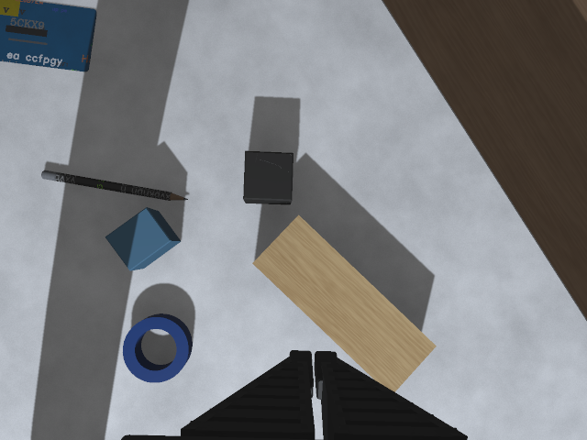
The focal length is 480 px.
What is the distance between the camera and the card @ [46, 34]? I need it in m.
Roughly 0.403 m

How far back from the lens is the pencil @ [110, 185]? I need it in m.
Roughly 0.393 m

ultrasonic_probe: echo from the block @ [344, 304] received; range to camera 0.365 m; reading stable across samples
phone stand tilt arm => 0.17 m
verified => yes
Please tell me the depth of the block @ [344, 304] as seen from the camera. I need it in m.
0.365 m

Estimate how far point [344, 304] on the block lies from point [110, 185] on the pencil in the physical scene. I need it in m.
Roughly 0.21 m

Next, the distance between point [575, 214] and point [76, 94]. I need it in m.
Roughly 1.027 m

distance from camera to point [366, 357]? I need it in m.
Roughly 0.364 m

